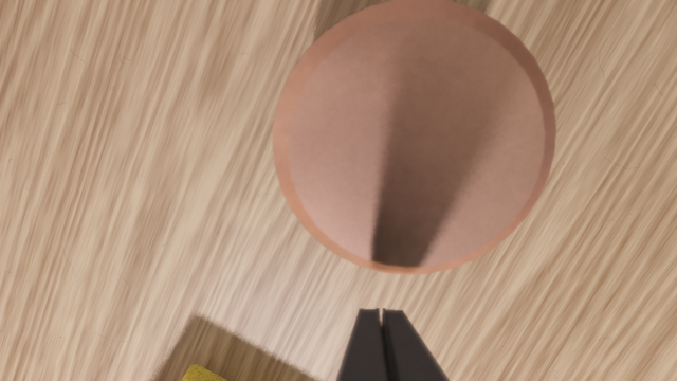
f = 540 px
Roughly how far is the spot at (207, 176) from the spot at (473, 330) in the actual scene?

About 15.3 centimetres, straight-line.

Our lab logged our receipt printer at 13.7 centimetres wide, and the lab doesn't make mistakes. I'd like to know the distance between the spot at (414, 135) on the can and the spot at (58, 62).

Straight line: 18.7 centimetres.

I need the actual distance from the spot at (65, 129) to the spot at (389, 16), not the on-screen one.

approx 19 centimetres

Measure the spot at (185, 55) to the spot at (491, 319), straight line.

It comes to 19.4 centimetres.

